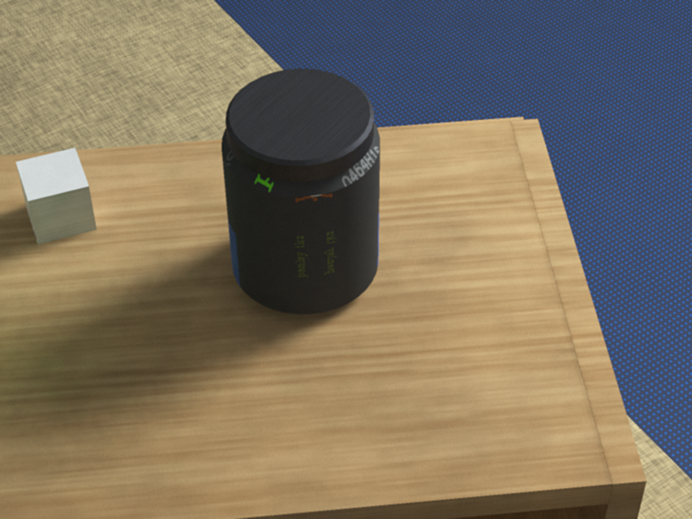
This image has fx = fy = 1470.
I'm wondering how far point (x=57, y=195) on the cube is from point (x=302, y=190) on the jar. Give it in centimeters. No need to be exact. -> 17
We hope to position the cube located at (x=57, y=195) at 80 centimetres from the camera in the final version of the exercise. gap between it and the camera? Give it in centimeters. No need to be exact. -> 83
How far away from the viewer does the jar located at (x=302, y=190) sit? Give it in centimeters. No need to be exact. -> 74
